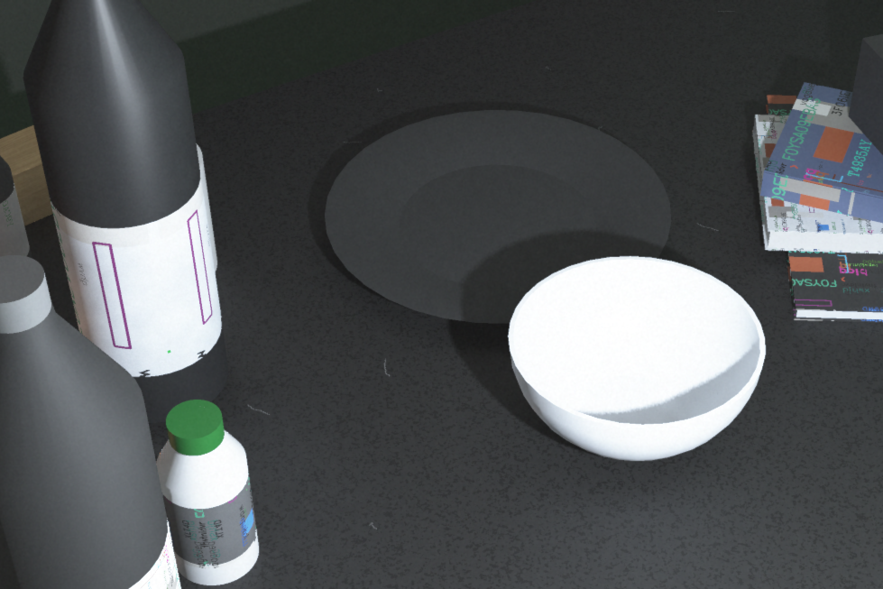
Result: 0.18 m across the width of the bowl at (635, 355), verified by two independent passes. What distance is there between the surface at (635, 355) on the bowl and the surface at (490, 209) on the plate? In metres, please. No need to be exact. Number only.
0.22
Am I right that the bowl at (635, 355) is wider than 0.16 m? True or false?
true
